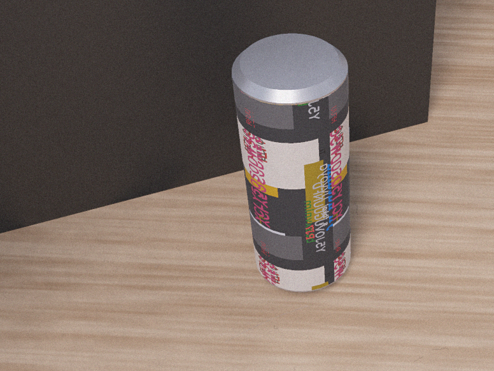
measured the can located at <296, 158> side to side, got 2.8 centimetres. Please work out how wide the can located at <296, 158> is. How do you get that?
True size = 2.8 cm (as stated)
So the width is 2.8 cm.
